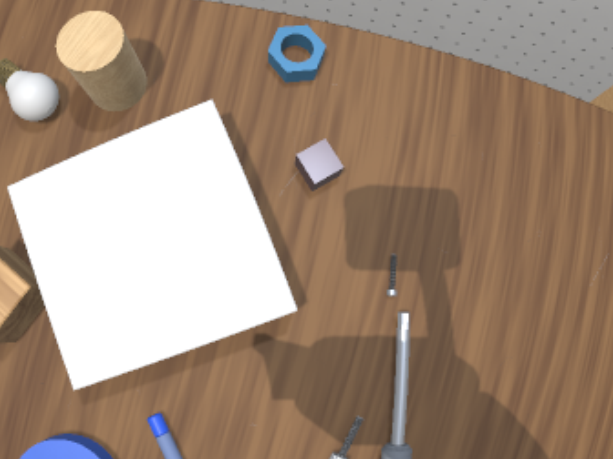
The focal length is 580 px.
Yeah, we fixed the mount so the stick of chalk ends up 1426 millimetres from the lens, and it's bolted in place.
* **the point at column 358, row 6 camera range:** 919 millimetres
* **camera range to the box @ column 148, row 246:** 300 millimetres
